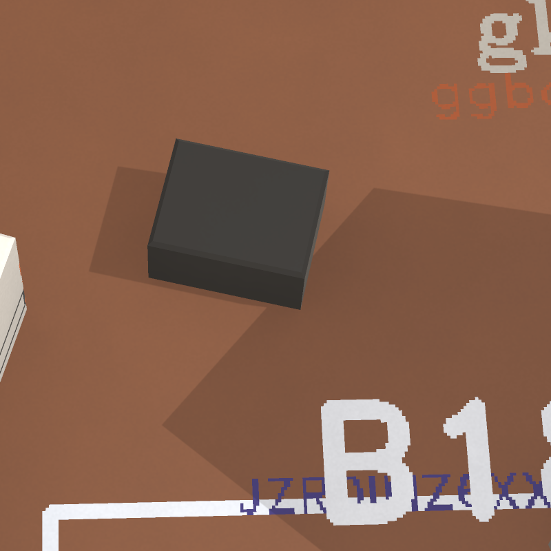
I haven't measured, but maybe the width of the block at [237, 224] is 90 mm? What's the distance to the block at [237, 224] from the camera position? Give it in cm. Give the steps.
Actual span: about 3.5 cm
Edge pixels: (157, 206), (315, 240)
Span in the image = sqrt((315 - 157)^2 + (240 - 206)^2) = 162 px
Focal length: about 2100 px
Distance from the camera = focal length * actual span / span in the image = 2100 * 3.5 / 162 = 45.4 cm
